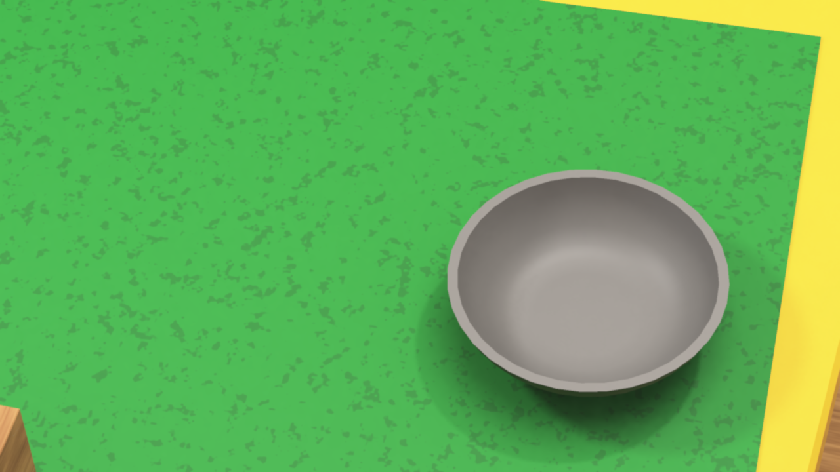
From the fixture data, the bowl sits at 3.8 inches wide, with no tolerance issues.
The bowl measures 3.8 inches across.
